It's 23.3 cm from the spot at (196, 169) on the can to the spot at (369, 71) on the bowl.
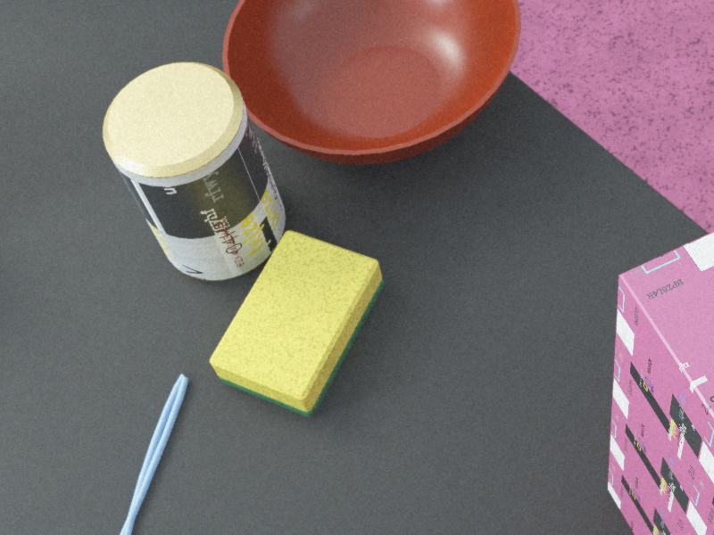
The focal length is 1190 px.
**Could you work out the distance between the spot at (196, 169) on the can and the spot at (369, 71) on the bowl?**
23.3 cm

